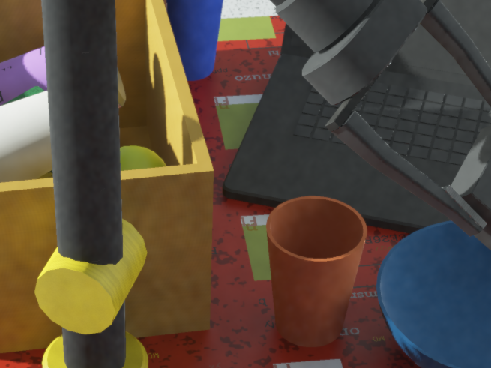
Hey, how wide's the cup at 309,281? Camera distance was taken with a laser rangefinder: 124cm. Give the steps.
Depth = 124.0 cm (given)
Endpoints: (269, 259), (354, 282)
Span in pixels = sqrt((354 - 269)^2 + (282 - 259)^2) = 88 px
Focal length: about 1530 px
Actual span = depth * span in pixels / focal length = 124.0 * 88 / 1530 = 7.1 cm
